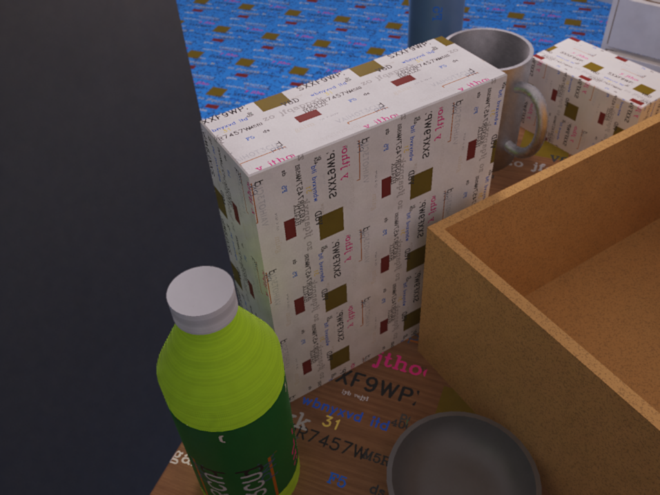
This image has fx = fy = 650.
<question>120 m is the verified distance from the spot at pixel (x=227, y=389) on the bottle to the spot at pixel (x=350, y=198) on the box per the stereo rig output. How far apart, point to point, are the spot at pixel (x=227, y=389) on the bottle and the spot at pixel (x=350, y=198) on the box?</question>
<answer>It looks closer to 120 millimeters, so I'd double-check that 120 m.</answer>
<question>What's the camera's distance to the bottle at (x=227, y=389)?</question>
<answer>300 millimeters.</answer>
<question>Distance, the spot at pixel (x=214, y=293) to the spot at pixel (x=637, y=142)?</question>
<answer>324 millimeters.</answer>
